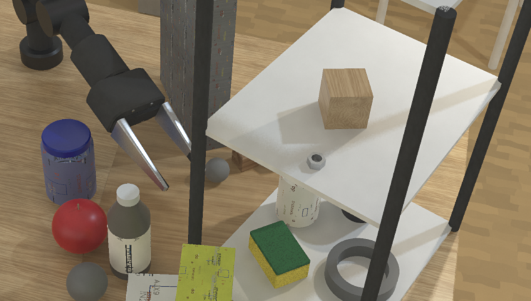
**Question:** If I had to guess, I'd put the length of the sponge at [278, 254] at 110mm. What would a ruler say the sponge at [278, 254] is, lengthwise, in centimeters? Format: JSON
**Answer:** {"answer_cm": 9.2}

